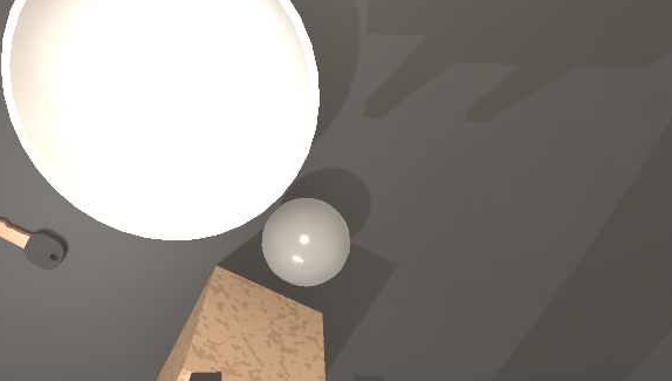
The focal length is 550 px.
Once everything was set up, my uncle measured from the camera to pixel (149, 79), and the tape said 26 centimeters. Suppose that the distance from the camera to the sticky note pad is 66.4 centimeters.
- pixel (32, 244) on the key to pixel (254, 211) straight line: 13.7 centimeters
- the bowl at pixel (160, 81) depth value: 26.1 centimeters
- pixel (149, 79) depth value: 26 centimeters
